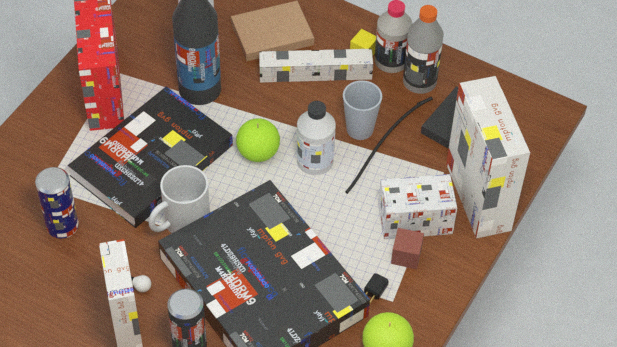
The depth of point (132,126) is 2.37 meters.
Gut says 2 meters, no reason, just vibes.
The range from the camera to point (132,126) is 2.37 meters.
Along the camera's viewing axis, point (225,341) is 2.15 meters out.
